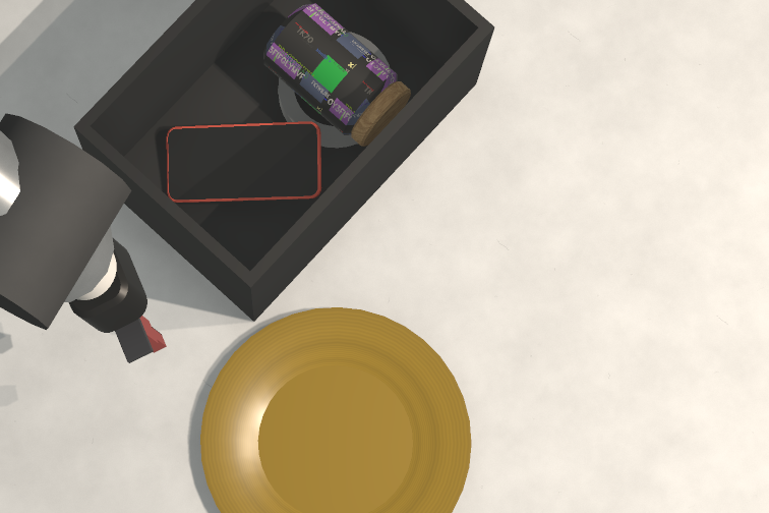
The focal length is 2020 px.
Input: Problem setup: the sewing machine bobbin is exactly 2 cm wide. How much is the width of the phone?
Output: Around 7 cm, I'd say.
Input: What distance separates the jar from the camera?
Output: Estimated at 175 cm.
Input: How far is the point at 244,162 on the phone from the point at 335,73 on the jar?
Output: Somewhere around 12 cm.
